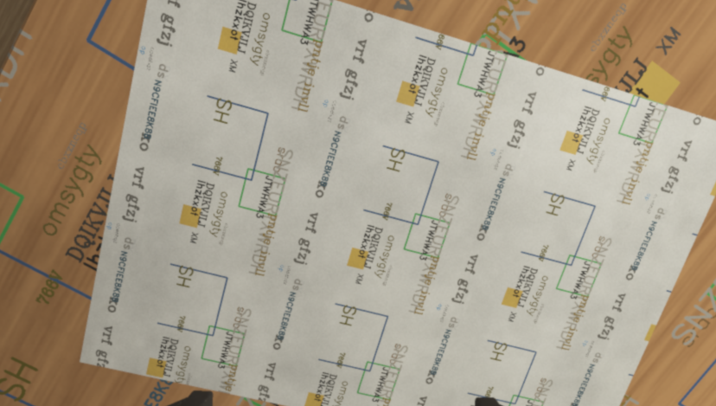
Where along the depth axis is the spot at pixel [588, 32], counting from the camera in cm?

24.4

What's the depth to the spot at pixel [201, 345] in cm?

27

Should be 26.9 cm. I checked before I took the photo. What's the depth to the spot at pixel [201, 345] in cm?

26.9

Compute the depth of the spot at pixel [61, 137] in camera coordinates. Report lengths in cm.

23.9

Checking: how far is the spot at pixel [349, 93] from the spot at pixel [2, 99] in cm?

15.9

